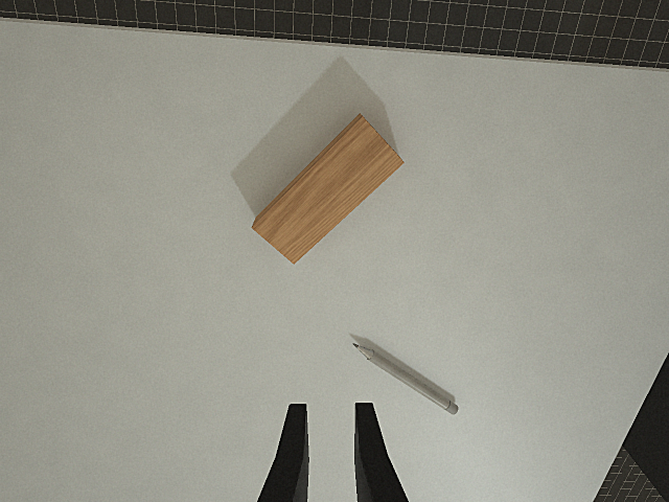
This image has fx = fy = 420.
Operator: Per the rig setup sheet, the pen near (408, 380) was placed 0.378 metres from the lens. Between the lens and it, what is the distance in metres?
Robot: 0.378 m
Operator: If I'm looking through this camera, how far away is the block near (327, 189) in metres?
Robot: 0.288 m
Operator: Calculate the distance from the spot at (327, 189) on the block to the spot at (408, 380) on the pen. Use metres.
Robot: 0.197 m
